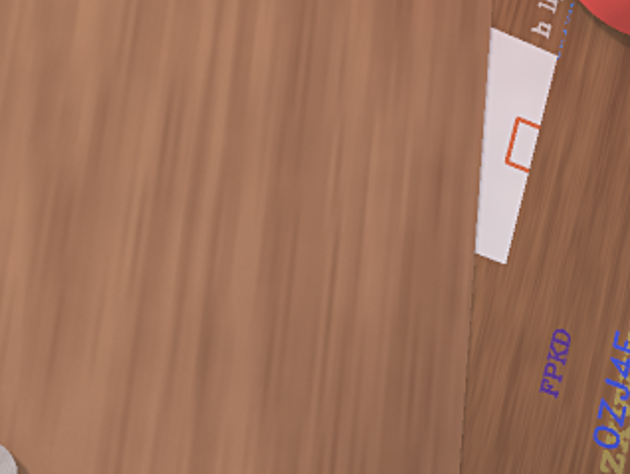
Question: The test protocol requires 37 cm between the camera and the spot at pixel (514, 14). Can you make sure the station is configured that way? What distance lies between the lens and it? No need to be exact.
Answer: It's 35 cm away.

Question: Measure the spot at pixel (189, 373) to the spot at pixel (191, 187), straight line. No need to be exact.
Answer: It's about 6 cm.

